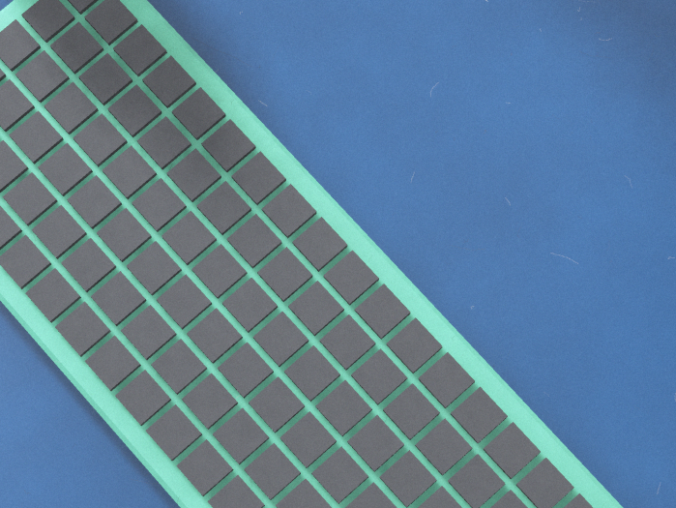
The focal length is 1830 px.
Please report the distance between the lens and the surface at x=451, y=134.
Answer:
77.5 centimetres
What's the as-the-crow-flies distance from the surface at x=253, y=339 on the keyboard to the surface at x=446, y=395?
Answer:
8.1 centimetres
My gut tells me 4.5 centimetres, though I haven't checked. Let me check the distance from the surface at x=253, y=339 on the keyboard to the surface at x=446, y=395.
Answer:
8.1 centimetres
